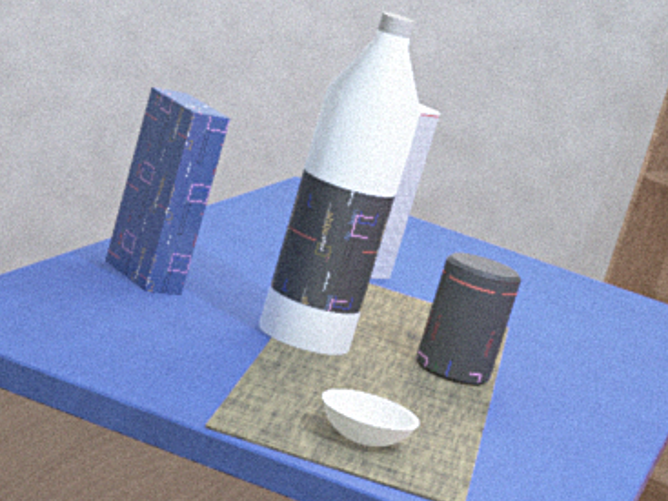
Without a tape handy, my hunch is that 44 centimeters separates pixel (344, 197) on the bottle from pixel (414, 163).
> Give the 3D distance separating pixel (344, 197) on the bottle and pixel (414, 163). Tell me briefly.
Around 39 centimeters.
